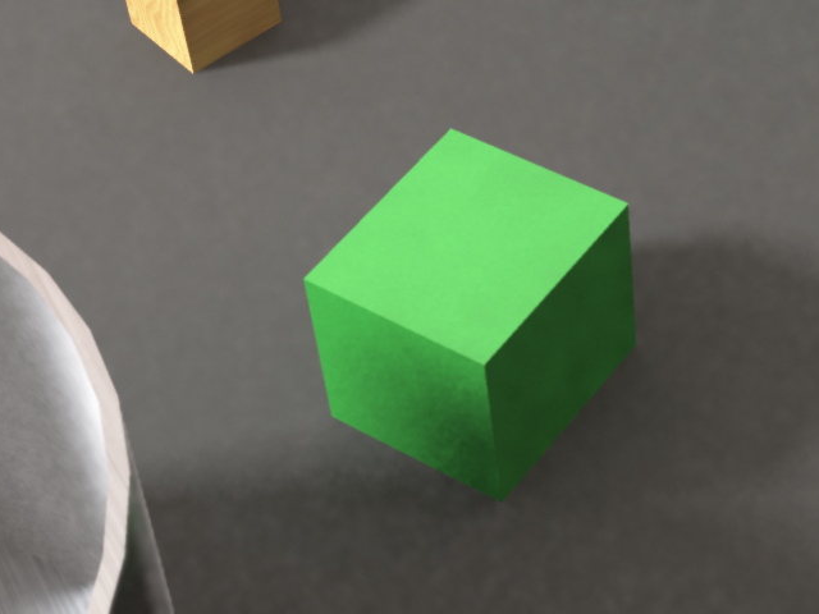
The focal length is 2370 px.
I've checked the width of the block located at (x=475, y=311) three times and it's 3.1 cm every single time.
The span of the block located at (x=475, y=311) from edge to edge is 3.1 cm.
